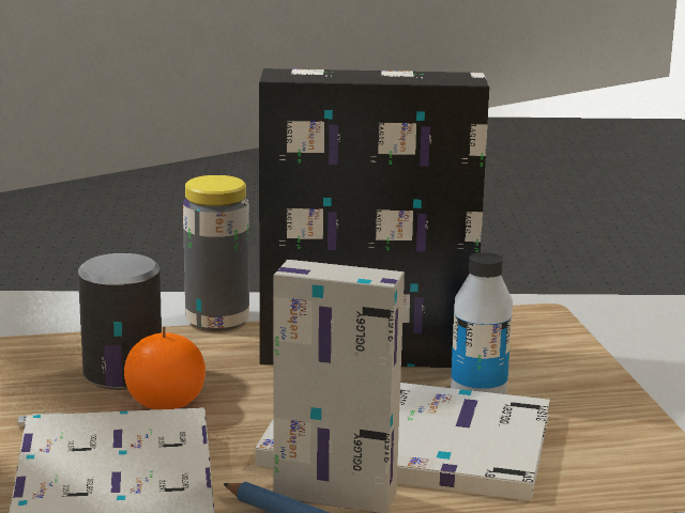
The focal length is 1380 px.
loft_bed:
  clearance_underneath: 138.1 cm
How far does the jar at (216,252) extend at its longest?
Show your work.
Depth ≈ 139.1 cm
Edge pixels: (216, 175), (216, 330)
Apparent size = 330 − 175 = 155 px
Physical size = depth × apparent size ÷ focal length = 139.1 × 155 ÷ 1380 = 15.6 cm
